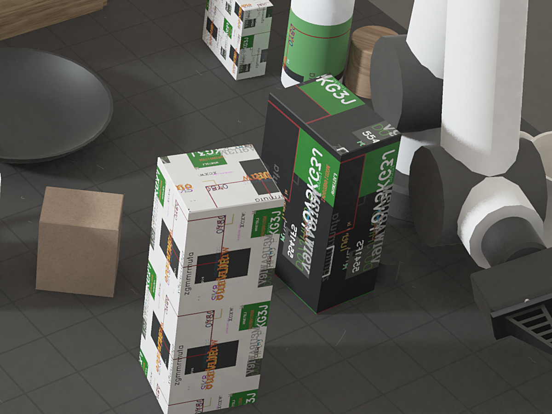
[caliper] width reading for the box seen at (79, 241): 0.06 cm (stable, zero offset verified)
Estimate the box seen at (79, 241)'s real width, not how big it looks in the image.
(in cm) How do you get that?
0.06 cm can't be right, so I'll go by the picture.
Distance from the camera ≈ 170.9 cm
Endpoints: (38, 237), (119, 246)
Apparent span = √((119 - 38)² + (246 - 237)²) = 81 px
Focal length ≈ 2140 px
Actual span = distance from the camera × apparent span / focal length = 170.9 × 81 / 2140 = 6.5 cm
